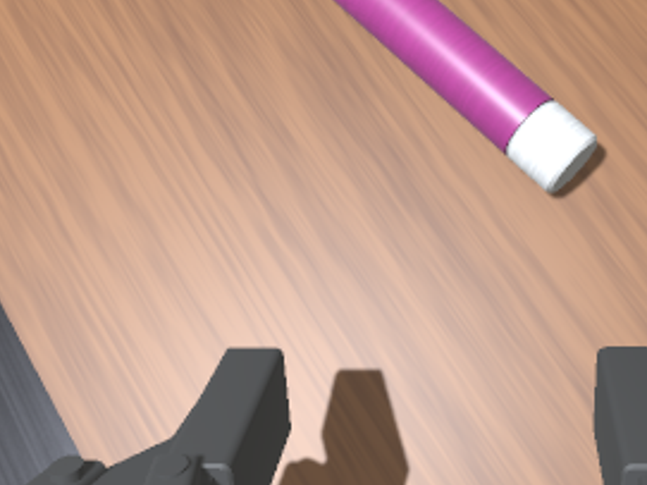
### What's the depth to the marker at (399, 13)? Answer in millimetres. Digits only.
202

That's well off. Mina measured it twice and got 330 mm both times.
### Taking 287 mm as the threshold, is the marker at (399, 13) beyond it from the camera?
yes

